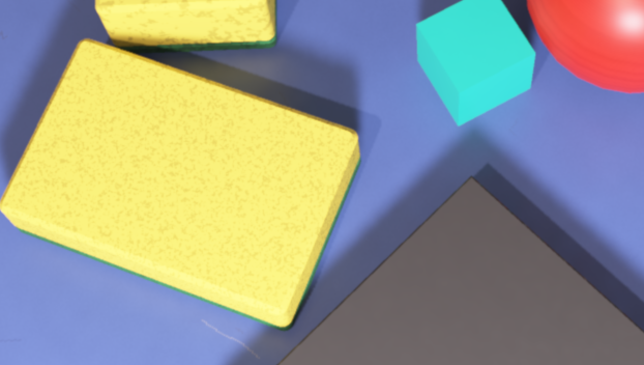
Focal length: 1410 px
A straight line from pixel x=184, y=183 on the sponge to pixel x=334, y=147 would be 2.1 inches long.
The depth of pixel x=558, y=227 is 19.8 inches.
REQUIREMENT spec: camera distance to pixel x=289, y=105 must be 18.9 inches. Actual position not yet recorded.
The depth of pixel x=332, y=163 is 19.3 inches.
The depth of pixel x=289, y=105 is 20.8 inches.
